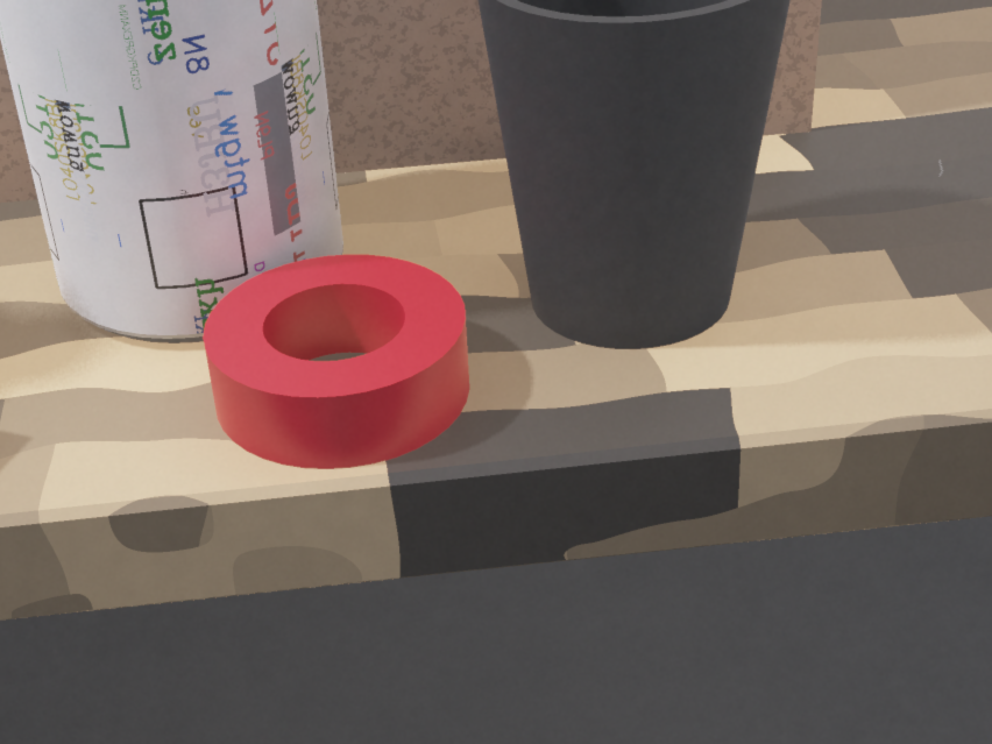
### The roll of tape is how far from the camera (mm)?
340 millimetres

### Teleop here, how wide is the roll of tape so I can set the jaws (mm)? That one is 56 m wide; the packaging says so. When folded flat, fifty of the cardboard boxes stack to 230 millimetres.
Roughly 56 millimetres. The 56 m figure must have the wrong number or unit.

